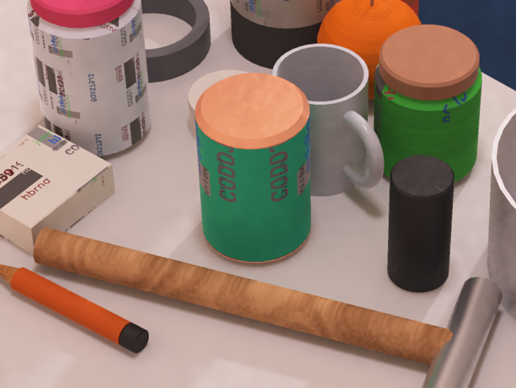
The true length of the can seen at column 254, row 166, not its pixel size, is 13 centimetres.
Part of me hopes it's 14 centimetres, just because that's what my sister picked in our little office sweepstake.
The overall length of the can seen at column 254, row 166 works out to 13 centimetres.
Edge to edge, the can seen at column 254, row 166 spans 7 centimetres.
